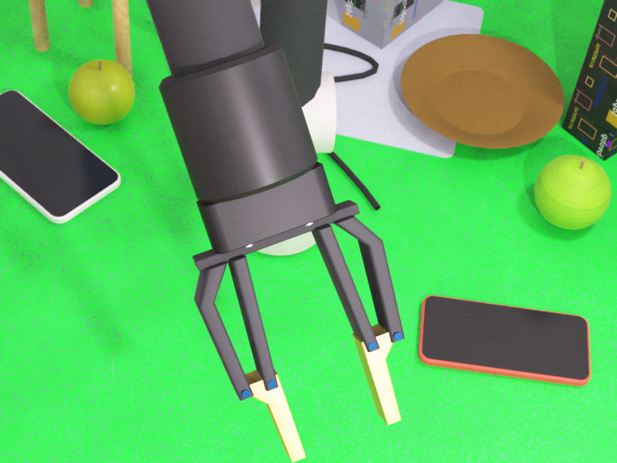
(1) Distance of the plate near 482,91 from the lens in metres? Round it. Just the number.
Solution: 1.19
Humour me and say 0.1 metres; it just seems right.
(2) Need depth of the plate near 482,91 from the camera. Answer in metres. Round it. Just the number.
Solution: 1.19
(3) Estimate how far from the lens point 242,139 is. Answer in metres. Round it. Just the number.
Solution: 0.6
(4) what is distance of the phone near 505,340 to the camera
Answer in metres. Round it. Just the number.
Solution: 0.99
